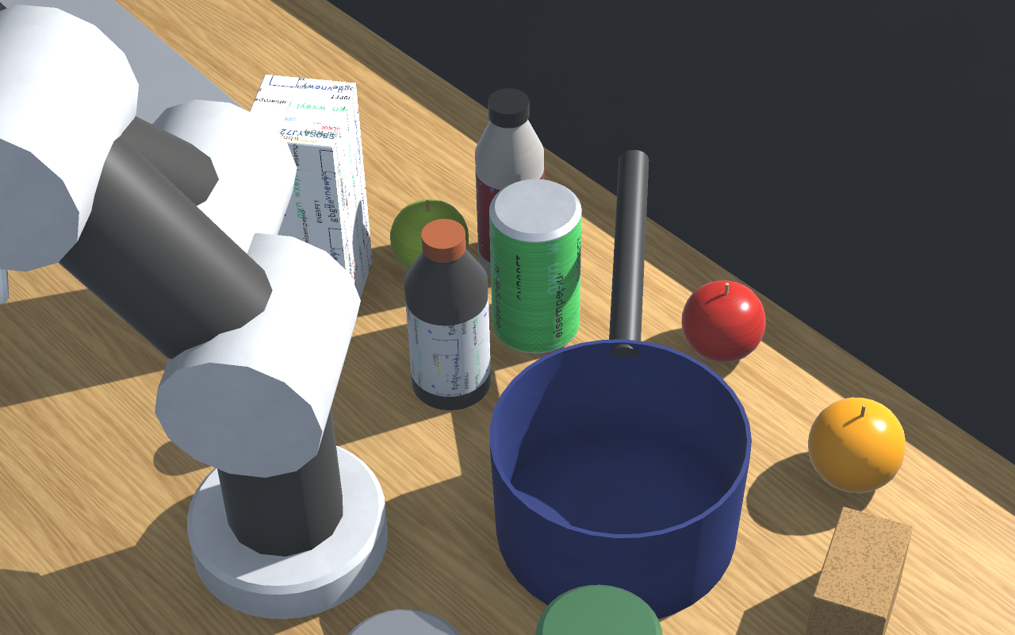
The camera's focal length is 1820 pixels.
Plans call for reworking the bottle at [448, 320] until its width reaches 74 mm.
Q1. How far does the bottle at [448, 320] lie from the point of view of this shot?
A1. 1261 mm

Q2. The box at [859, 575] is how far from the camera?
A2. 1141 mm

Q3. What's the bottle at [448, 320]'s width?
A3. 57 mm

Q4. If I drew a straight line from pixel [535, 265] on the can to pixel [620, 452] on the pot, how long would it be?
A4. 146 mm

